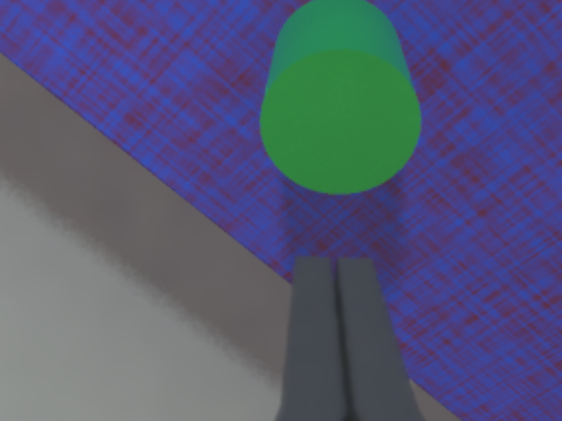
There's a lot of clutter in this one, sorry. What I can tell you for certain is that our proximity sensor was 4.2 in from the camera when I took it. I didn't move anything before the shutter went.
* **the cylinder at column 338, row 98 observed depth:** 5.6 in
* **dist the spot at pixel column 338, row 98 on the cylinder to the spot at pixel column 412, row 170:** 2.7 in
